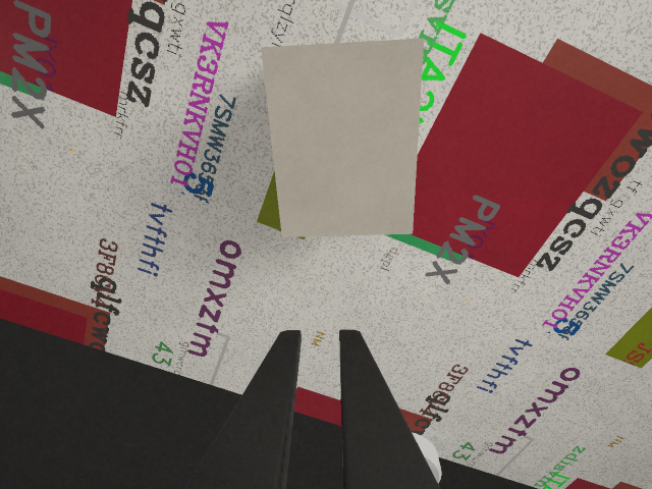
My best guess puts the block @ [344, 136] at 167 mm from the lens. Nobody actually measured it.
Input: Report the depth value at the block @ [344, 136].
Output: 162 mm.
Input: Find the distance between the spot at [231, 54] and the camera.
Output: 234 mm.
